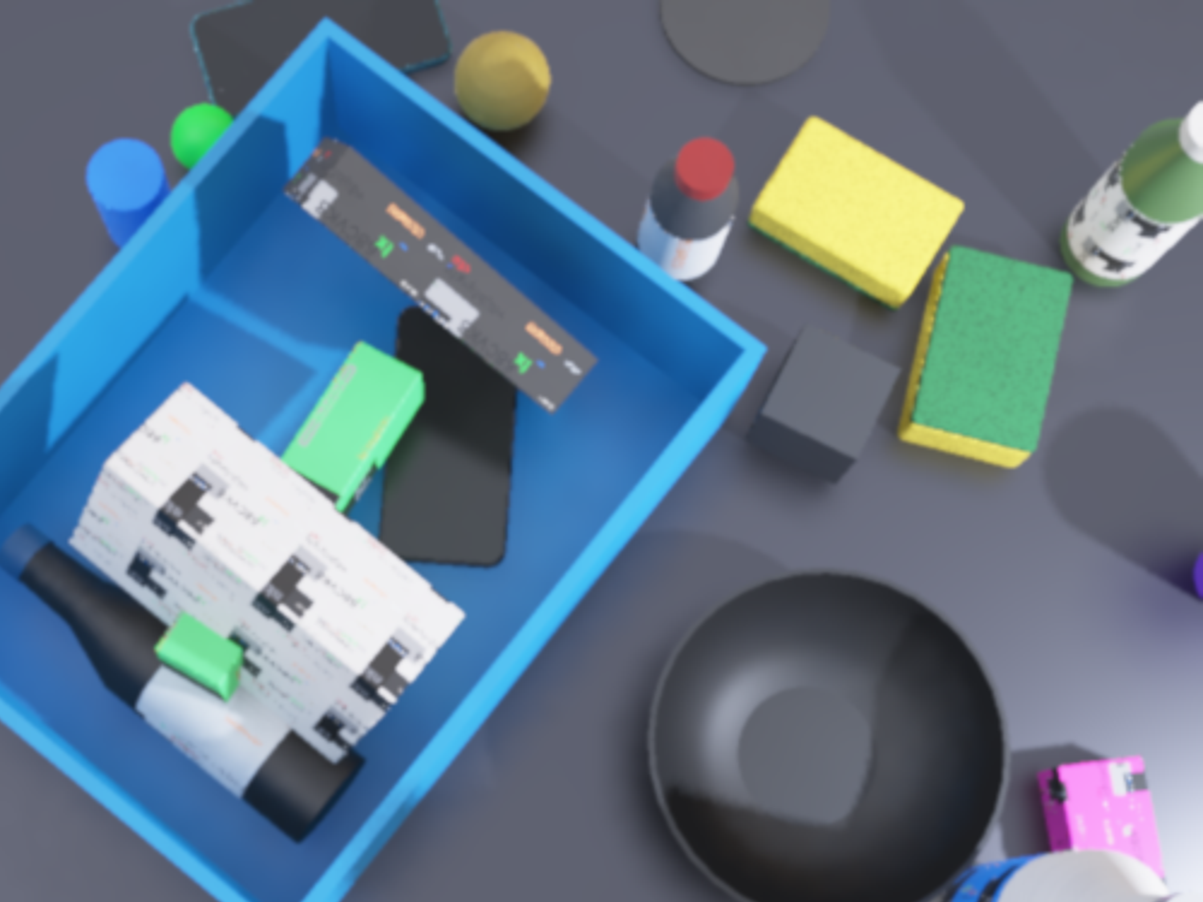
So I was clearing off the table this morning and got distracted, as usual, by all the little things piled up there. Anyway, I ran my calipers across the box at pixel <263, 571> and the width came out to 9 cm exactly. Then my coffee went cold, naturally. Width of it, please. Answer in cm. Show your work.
Physical size = 9.0 cm (from the question)
No estimate is needed, so the answer is 9.0 cm.
